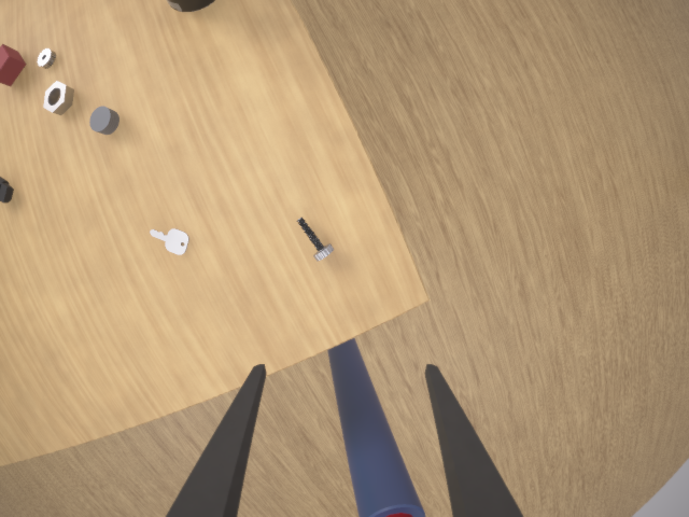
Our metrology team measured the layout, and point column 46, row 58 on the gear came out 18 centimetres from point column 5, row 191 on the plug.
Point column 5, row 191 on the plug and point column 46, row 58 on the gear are 18 centimetres apart.
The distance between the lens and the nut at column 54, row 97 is 28 centimetres.
